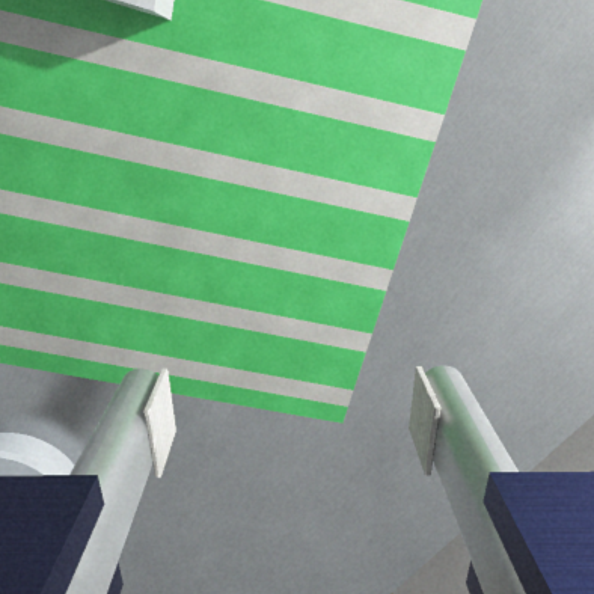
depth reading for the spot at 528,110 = 0.247 metres
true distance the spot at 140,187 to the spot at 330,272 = 0.114 metres
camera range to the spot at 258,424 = 0.323 metres
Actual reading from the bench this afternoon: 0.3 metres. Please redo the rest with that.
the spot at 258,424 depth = 0.3 metres
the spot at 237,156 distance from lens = 0.234 metres
